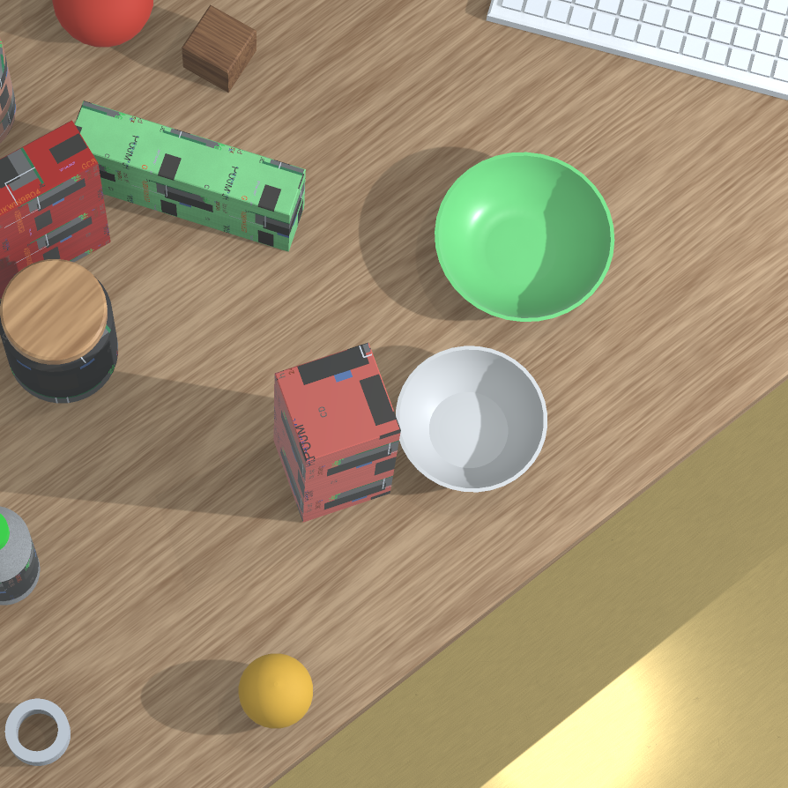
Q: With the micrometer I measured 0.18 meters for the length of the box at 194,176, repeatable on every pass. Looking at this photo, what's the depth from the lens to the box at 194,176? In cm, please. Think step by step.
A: Actual span ~ 18.0 cm, as given
Edge pixels: (87, 145), (302, 212)
Span in the image = sqrt((302 - 87)**2 + (212 - 145)**2) = 225 px
Focal length ~ 2790 px
Distance from the camera = focal length * actual span / span in the image = 2790 * 18.0 / 225 = 223.2 cm
